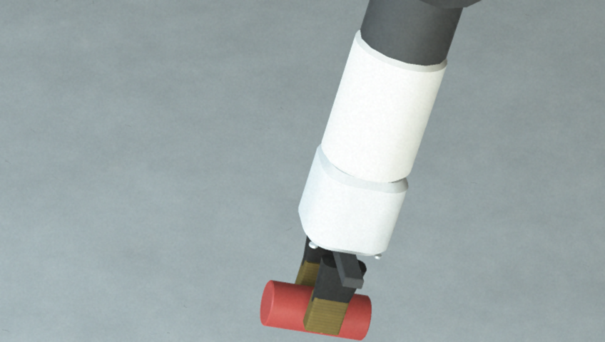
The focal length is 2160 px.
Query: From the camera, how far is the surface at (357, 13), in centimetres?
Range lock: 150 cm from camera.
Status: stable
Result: 150 cm
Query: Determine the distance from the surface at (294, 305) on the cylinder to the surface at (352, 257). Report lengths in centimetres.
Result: 3.8 cm
